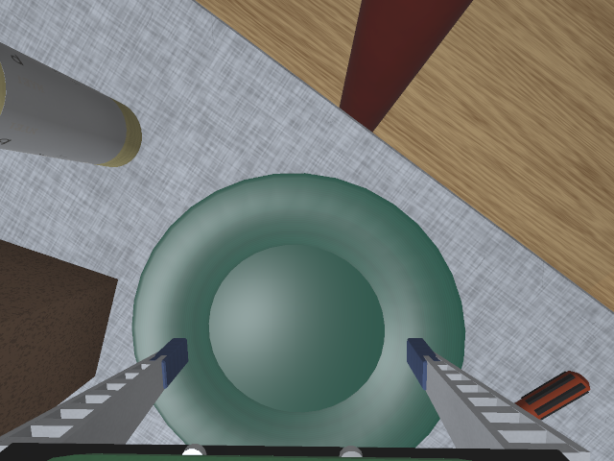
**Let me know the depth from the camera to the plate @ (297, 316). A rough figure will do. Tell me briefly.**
Its depth is about 19 centimeters.

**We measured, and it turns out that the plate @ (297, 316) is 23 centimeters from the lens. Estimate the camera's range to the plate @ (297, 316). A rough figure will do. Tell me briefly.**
23 centimeters, going by the figure you gave.

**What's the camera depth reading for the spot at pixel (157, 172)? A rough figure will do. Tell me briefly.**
It's 23 centimeters away.

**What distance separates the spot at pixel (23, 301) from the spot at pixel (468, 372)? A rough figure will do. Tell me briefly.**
I get 37 centimeters.

